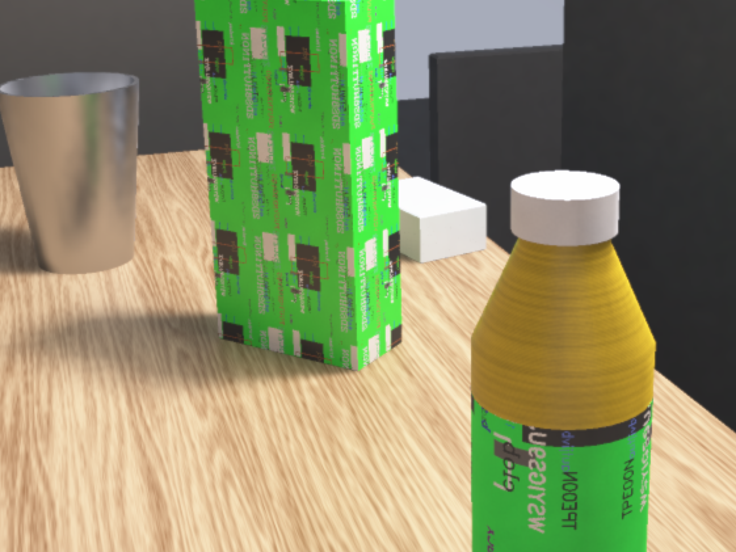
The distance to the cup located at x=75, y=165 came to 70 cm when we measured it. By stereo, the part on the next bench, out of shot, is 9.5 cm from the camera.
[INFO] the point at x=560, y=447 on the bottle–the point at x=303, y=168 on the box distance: 27.2 cm.
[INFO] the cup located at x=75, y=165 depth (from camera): 70 cm.
